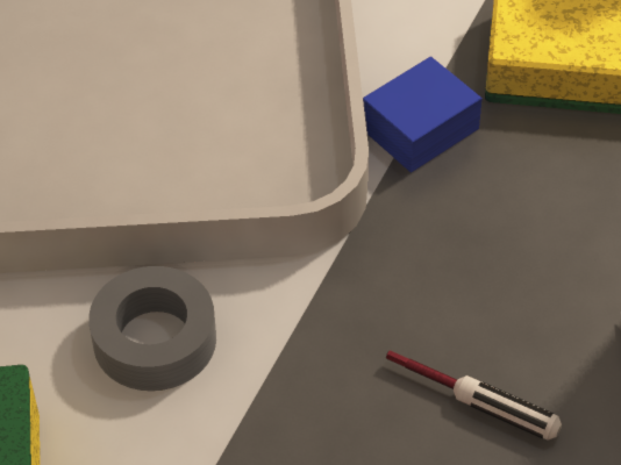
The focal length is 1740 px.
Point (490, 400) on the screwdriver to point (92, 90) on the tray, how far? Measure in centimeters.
27.2
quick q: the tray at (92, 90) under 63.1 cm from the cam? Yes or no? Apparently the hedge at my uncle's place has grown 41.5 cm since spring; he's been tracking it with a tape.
No
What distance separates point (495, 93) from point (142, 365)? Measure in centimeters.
24.2
